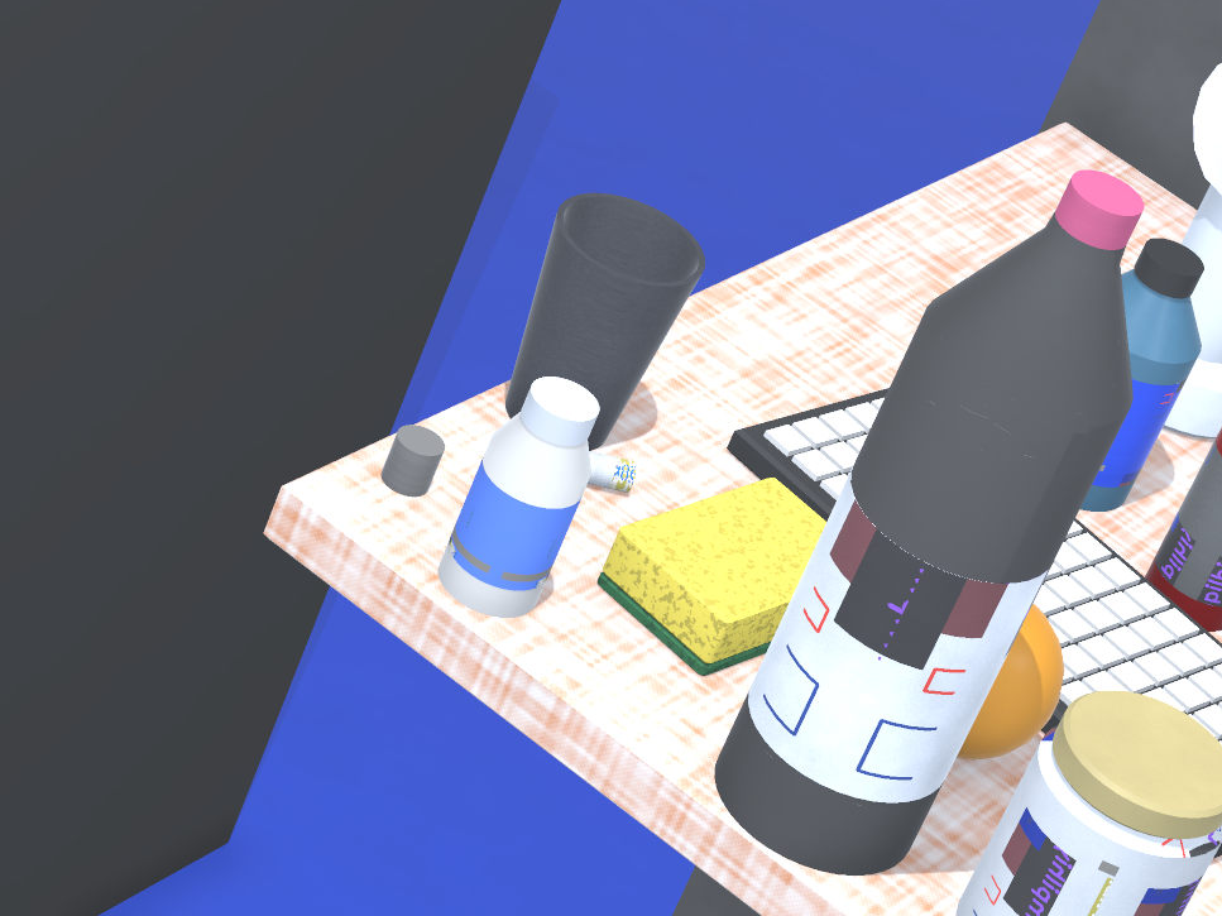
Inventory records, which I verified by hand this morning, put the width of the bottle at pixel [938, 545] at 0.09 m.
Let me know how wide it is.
0.09 m
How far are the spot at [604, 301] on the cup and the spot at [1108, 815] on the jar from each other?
~0.37 m
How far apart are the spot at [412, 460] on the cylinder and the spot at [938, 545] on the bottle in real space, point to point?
~0.3 m
